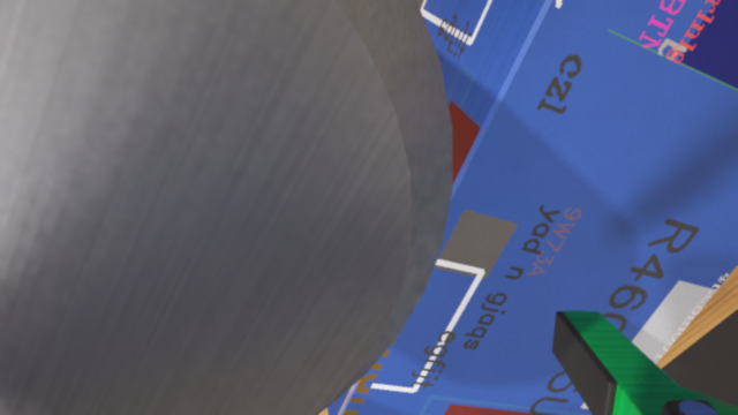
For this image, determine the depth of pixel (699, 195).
11.6 centimetres

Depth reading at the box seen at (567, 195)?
10.9 centimetres

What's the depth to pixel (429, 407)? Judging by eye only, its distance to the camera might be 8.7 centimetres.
13.5 centimetres

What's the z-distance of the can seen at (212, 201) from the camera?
2.9 centimetres

